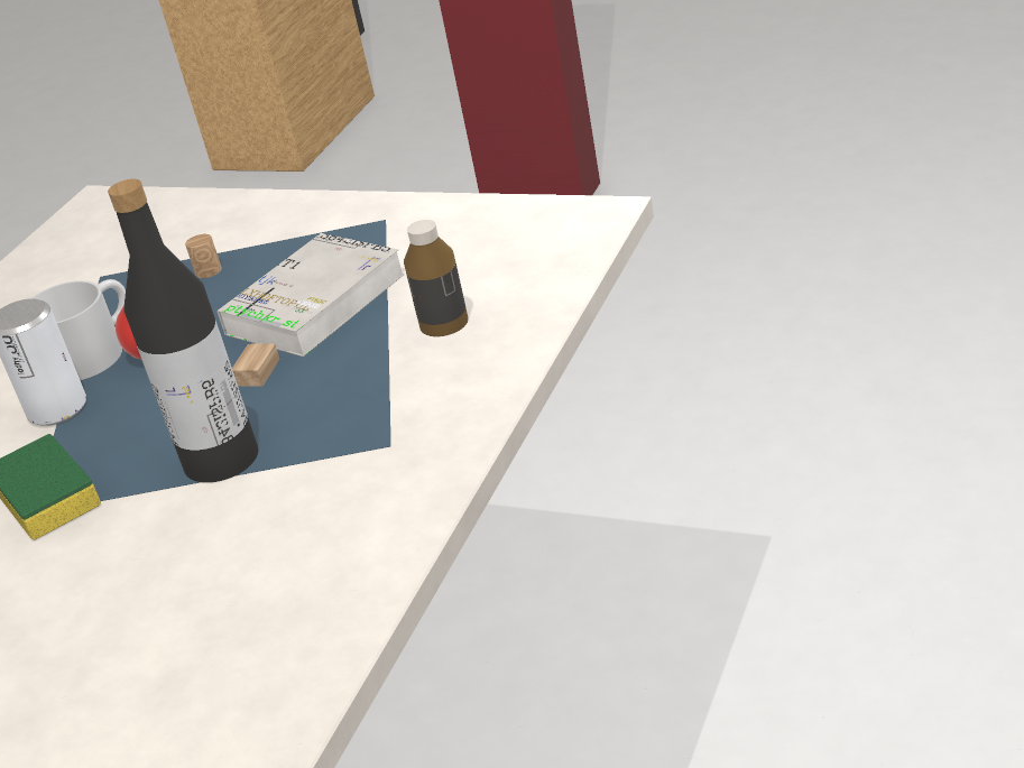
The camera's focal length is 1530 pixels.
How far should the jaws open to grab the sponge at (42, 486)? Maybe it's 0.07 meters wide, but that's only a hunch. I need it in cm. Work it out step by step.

Distance from the camera ≈ 146.4 cm
Endpoints: (5, 505), (79, 466)
Span in pixels = √((79 − 5)² + (505 − 466)²) = 84 px
Physical span = distance from the camera × span in pixels / focal length = 146.4 × 84 / 1530 = 8.0 cm
